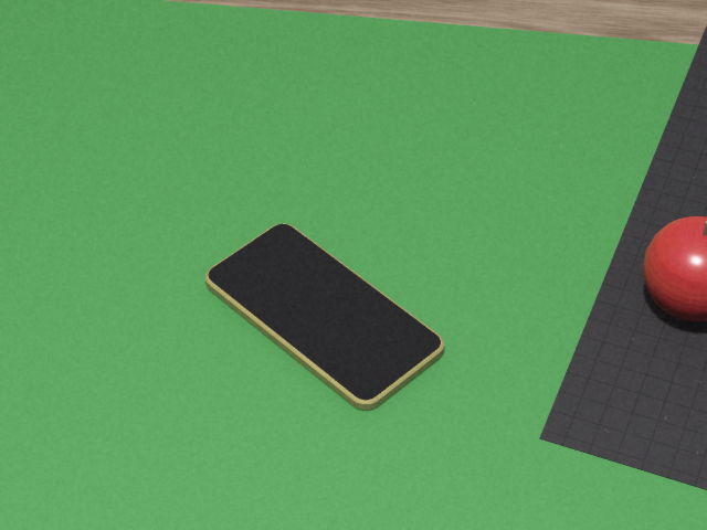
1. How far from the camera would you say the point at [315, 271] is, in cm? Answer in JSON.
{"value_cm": 102.2}
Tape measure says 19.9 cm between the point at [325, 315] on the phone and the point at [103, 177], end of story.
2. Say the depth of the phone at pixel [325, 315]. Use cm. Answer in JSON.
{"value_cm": 99.4}
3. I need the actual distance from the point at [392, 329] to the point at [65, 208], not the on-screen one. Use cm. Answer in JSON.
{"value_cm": 24.1}
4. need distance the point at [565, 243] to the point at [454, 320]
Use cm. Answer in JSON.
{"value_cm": 9.8}
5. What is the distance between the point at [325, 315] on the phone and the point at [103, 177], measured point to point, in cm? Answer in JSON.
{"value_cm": 19.9}
